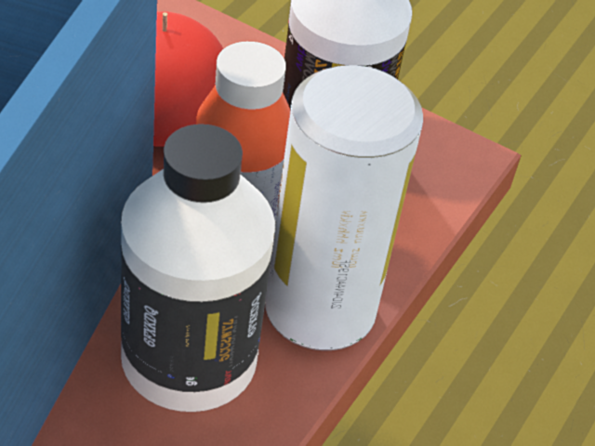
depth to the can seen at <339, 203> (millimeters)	509
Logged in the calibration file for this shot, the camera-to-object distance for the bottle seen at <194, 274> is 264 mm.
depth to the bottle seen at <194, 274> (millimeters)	264
